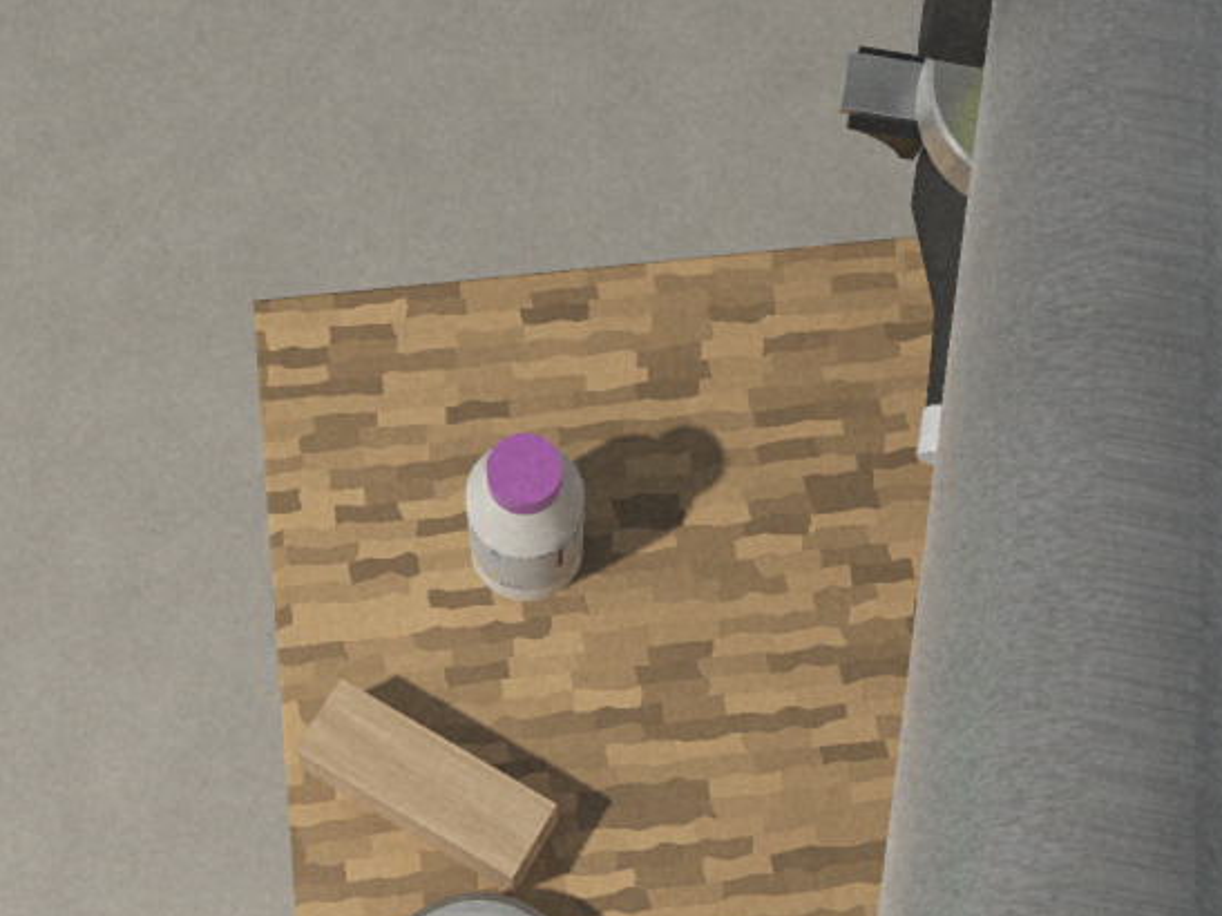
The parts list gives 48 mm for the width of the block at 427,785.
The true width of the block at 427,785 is 48 mm.
